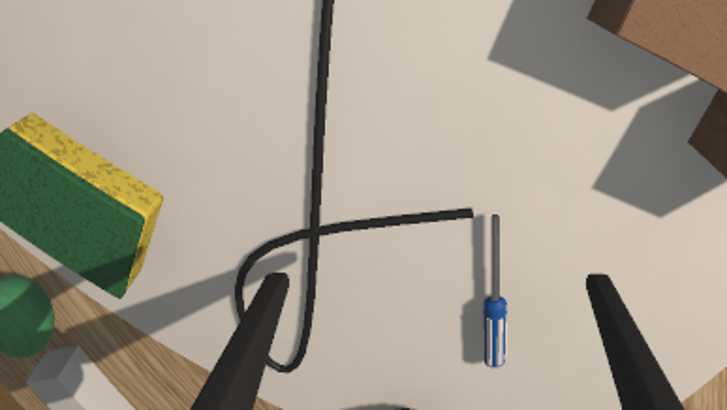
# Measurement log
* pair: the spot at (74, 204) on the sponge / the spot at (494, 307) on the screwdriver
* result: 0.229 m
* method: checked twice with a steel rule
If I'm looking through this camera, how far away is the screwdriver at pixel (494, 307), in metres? ~0.267 m
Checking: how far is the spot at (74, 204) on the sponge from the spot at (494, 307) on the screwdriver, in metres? 0.229 m
